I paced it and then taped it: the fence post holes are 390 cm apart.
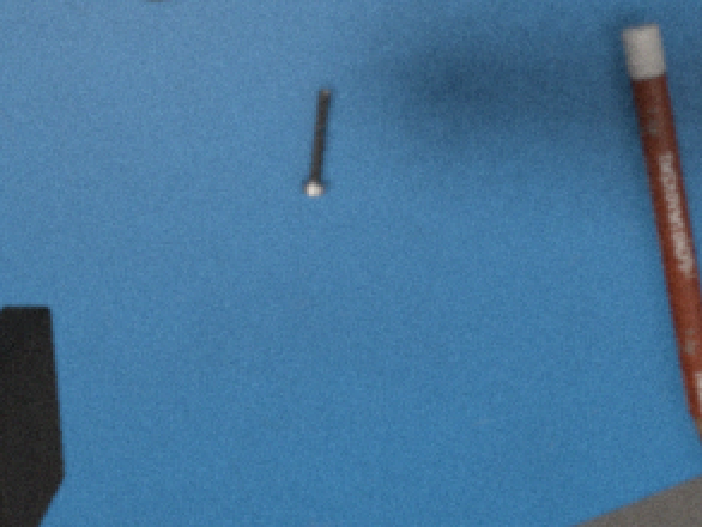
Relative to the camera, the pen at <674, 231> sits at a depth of 32.8 cm.
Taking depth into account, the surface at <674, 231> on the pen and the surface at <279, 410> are 13.4 cm apart.
